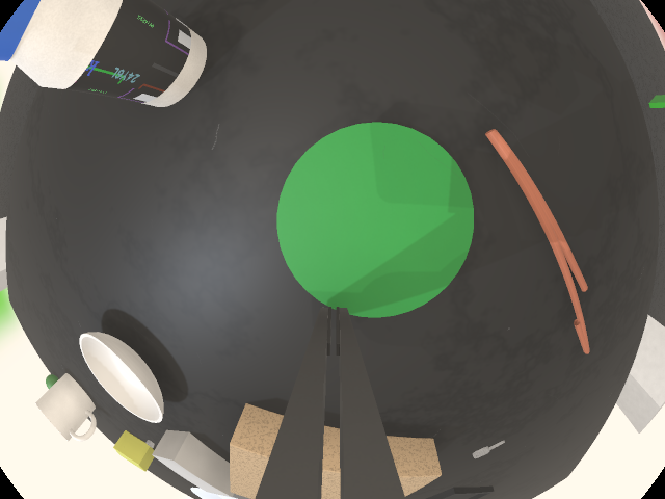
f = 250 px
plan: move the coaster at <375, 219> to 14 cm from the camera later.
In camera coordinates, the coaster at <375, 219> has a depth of 10.1 cm.
